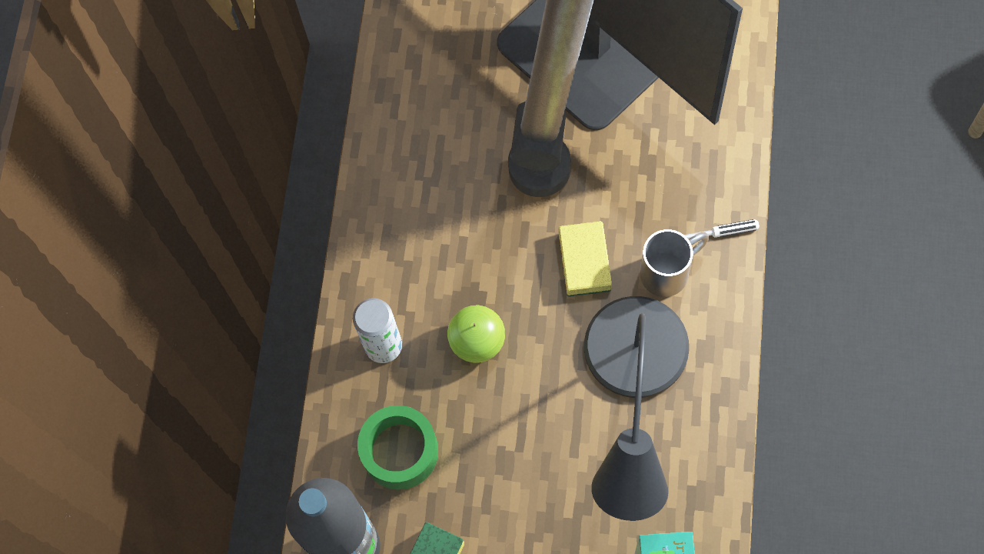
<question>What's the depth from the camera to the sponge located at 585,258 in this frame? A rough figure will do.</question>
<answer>The distance from the camera to the sponge located at 585,258 is 2.2 meters.</answer>
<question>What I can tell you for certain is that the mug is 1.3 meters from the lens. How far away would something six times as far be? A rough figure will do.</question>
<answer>Going by the figure you gave, it's 7.8 meters.</answer>
